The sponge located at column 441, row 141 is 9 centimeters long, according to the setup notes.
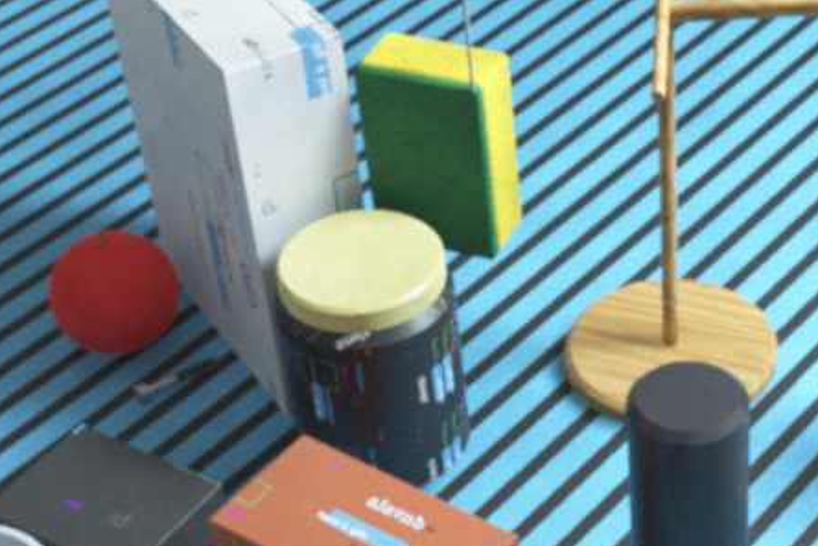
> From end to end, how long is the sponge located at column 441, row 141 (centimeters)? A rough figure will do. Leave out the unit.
9
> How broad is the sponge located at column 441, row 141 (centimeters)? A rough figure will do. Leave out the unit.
6
